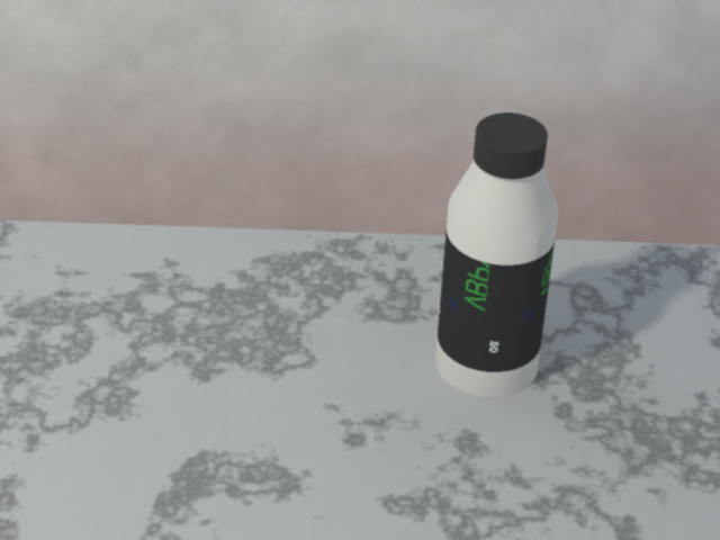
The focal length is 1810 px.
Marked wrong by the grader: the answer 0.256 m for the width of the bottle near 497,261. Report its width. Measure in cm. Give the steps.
Distance: about 77.8 cm
Edges: (445, 249), (551, 259)
Size in pixels = sqrt((551 - 445)^2 + (259 - 249)^2) = 106 px
Physical size = distance * size in pixels / focal length = 77.8 * 106 / 1810 = 4.6 cm
